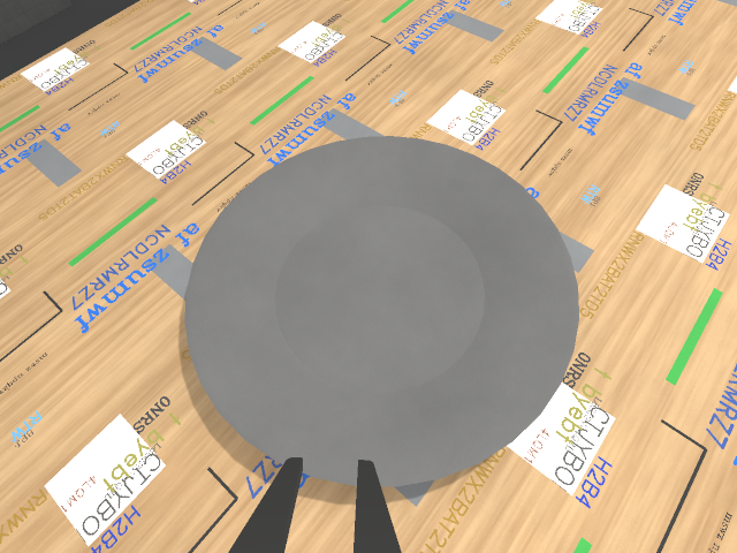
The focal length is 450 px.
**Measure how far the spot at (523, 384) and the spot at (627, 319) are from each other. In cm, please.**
8.1

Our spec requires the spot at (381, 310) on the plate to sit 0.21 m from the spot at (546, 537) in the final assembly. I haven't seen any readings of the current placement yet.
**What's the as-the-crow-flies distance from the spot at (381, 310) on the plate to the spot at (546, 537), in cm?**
13.4

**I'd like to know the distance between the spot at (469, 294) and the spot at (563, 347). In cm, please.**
5.8

